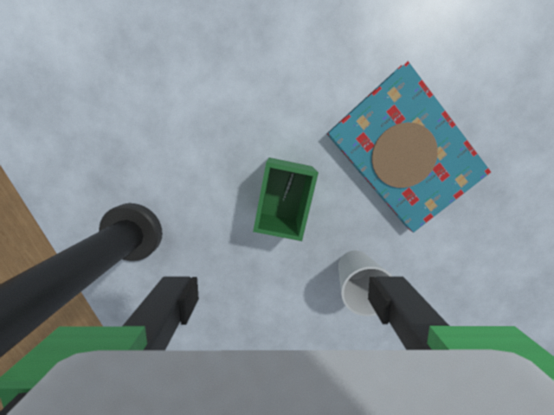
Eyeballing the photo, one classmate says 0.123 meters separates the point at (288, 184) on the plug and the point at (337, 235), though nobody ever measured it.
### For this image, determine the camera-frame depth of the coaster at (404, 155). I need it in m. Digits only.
0.384

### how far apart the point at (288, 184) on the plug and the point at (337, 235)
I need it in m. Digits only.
0.113

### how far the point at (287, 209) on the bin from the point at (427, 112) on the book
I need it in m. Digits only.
0.23

